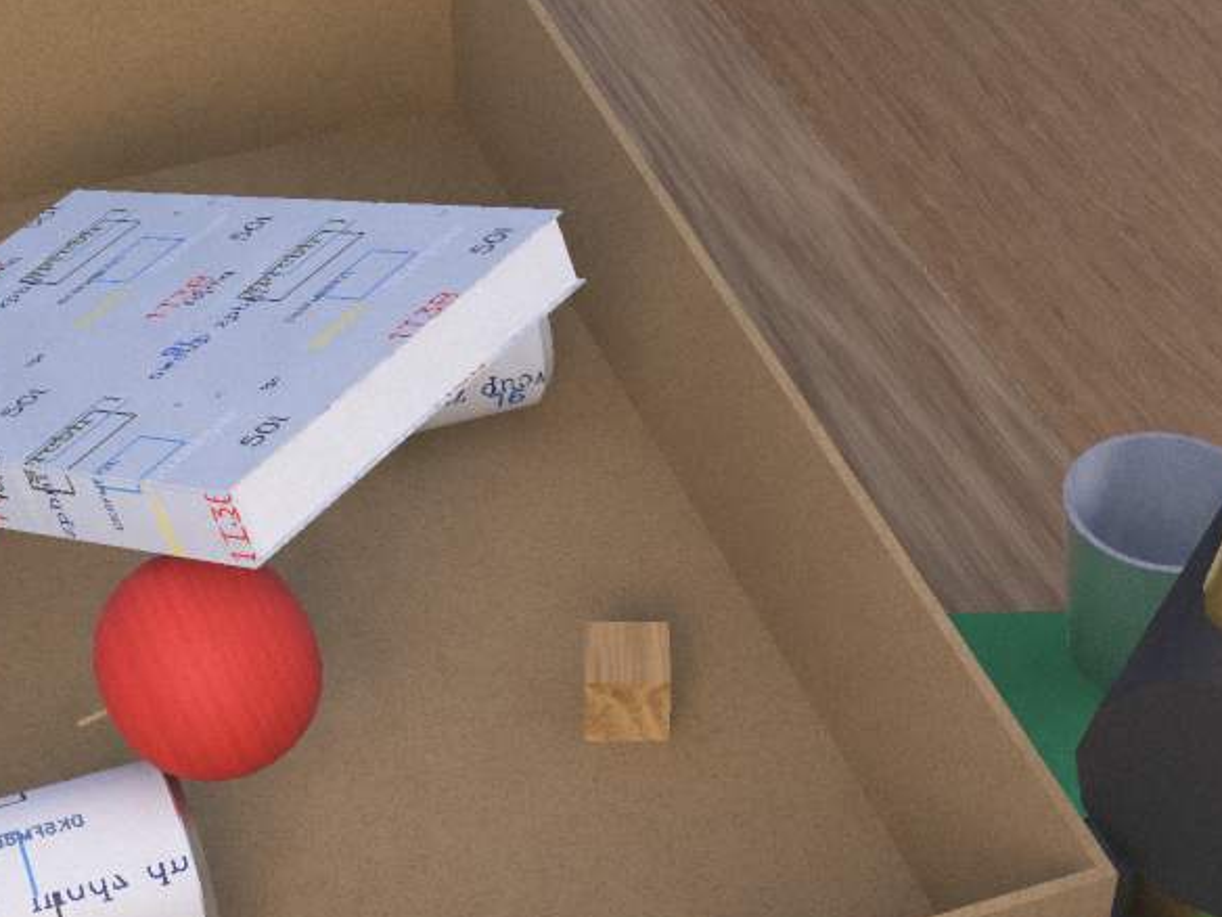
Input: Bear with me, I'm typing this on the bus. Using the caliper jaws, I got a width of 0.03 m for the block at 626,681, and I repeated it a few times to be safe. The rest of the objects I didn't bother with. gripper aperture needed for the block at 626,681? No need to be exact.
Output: 0.03 m wide.
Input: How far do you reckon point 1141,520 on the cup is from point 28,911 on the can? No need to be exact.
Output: It comes to 0.43 m.
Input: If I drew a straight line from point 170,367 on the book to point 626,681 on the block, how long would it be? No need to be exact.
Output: It comes to 0.2 m.
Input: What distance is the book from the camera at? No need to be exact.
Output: That's 0.93 m.
